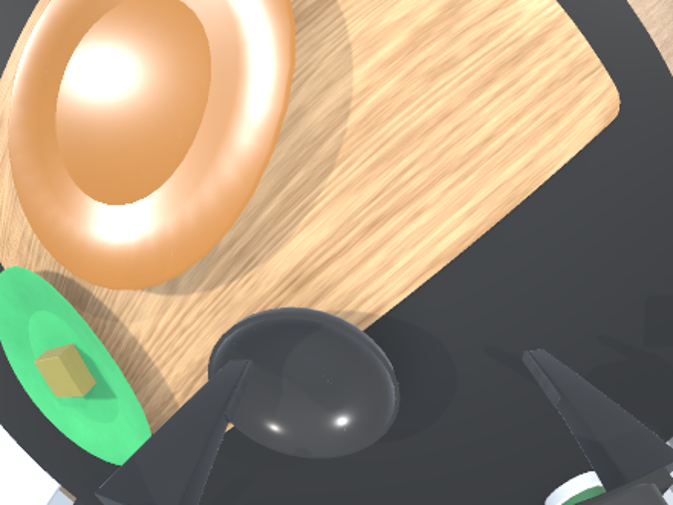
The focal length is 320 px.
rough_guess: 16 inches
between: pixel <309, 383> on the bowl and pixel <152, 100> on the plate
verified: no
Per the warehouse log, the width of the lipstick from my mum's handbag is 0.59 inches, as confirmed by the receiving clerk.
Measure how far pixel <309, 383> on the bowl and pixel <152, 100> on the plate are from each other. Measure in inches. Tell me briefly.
They're about 8.9 inches apart.
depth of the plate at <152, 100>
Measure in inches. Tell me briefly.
6.8 inches from the camera.
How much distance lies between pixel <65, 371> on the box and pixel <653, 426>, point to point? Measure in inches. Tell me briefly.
approx 26.8 inches
